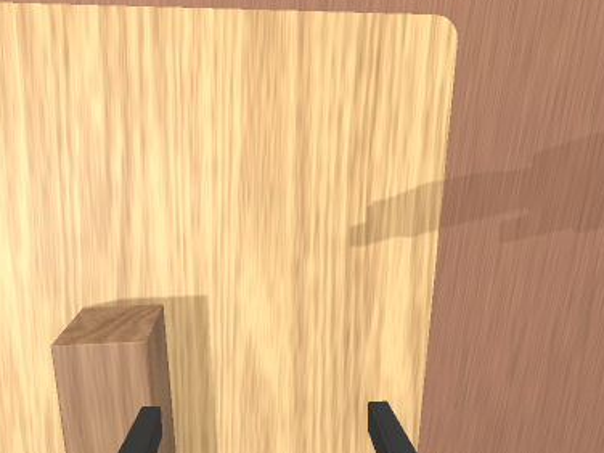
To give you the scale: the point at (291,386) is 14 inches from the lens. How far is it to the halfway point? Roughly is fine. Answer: 7 inches
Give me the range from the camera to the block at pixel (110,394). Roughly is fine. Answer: Approx. 11 inches
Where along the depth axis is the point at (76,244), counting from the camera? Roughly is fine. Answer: Approx. 13 inches
